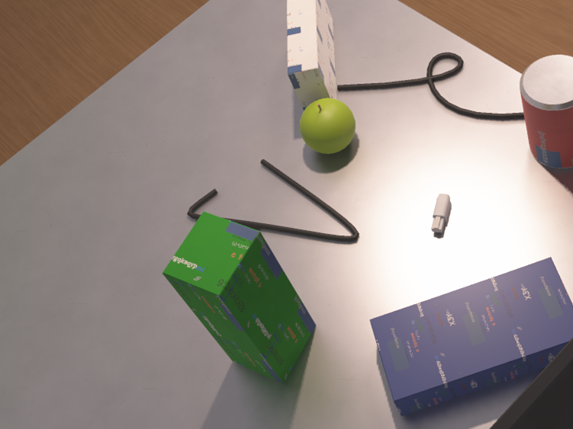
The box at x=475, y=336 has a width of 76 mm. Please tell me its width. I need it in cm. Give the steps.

Real size ≈ 7.6 cm (your figure)
No estimate is needed, so the answer is 7.6 cm.
